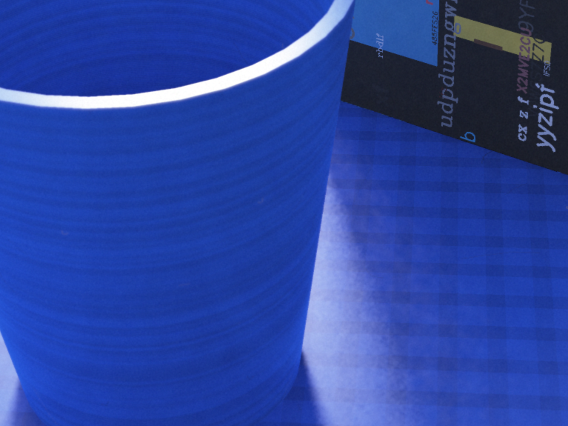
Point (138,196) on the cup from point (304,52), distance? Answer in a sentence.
The straight-line distance between point (138,196) on the cup and point (304,52) is 35 mm.

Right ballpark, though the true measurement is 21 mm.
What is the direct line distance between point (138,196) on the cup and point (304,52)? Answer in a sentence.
A straight line from point (138,196) on the cup to point (304,52) would be 21 mm long.

